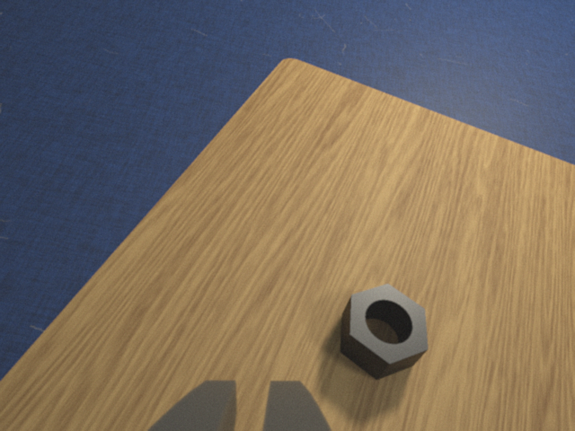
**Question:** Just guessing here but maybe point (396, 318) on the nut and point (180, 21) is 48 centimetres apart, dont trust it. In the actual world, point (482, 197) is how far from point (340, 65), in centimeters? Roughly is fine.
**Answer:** about 17 centimetres

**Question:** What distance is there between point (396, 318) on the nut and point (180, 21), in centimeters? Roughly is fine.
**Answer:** about 32 centimetres

